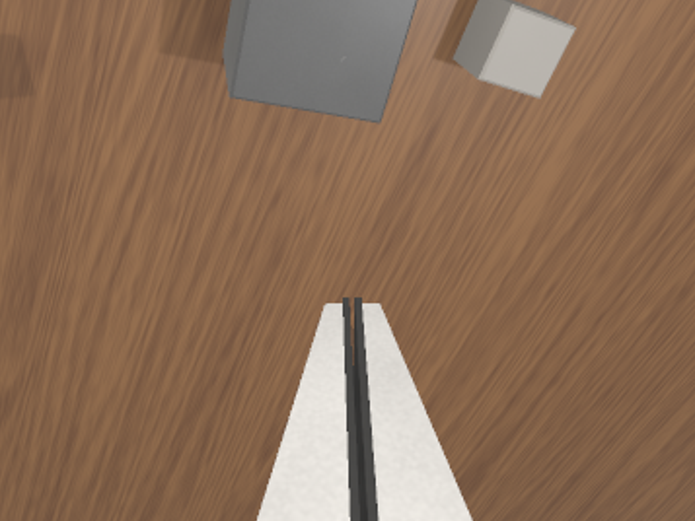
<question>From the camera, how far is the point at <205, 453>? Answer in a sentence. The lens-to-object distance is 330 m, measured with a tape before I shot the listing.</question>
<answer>It looks closer to 330mm, so I'd double-check that 330 m.</answer>
